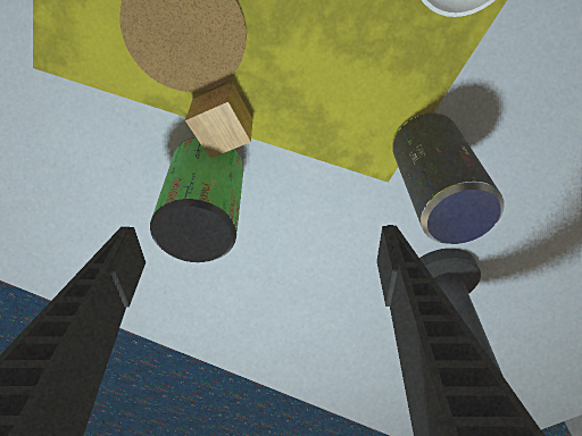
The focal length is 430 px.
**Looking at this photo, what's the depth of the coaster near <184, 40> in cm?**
The coaster near <184, 40> sits about 36.2 cm away.

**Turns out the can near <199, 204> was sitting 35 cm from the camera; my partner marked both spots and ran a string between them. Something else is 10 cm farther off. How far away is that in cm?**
It works out to 45 cm.

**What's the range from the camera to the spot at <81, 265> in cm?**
55 cm.

